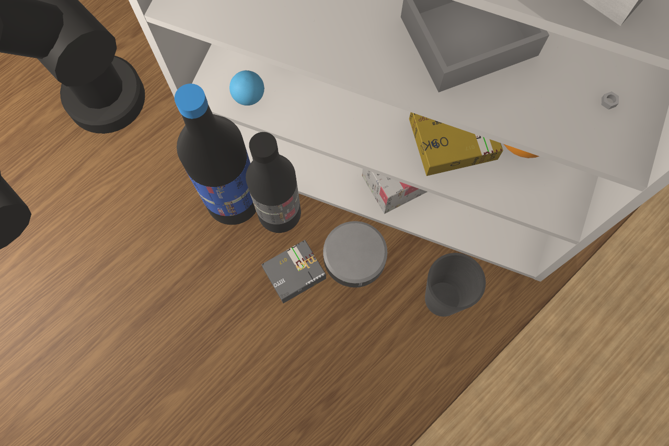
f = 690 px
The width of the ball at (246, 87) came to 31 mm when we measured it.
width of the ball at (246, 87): 31 mm
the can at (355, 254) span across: 68 mm
